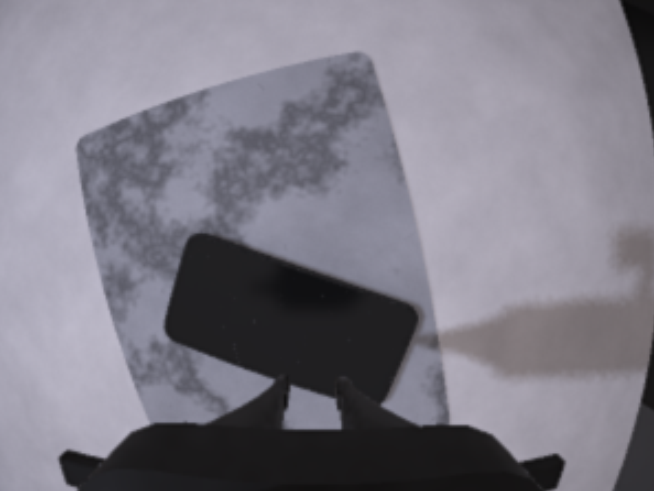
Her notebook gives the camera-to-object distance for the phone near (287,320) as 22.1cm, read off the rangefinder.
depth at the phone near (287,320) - 22.1cm.
